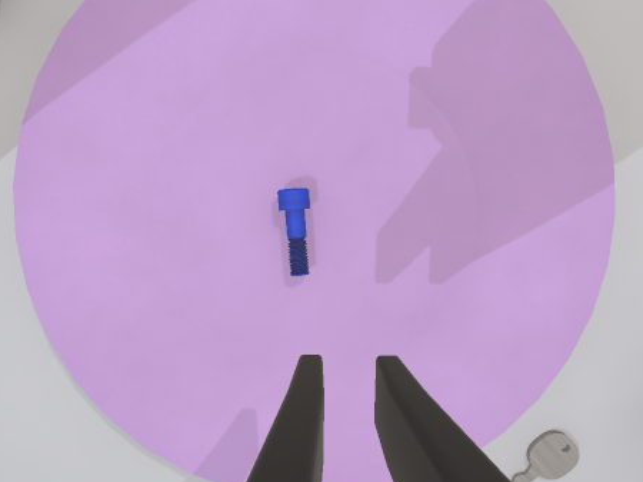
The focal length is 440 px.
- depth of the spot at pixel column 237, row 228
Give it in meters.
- approximately 0.182 metres
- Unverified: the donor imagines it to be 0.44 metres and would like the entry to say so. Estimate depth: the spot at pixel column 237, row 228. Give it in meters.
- approximately 0.182 metres
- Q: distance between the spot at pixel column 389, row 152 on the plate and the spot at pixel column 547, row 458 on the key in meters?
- approximately 0.152 metres
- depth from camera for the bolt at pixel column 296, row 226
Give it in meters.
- approximately 0.173 metres
